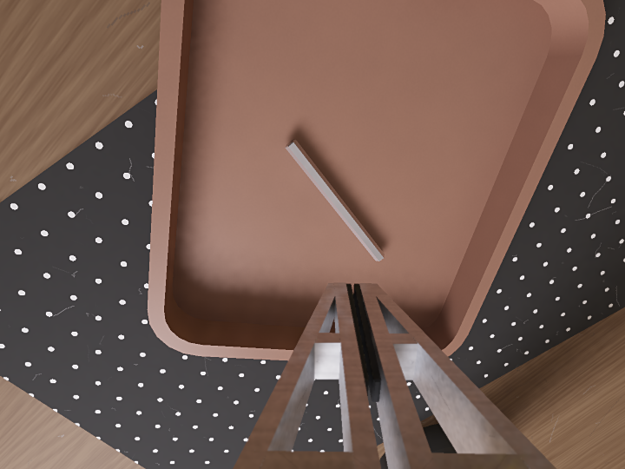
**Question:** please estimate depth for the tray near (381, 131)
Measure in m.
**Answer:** The depth of the tray near (381, 131) is 0.159 m.

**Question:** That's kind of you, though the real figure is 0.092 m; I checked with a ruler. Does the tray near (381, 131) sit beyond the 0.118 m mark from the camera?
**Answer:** No.

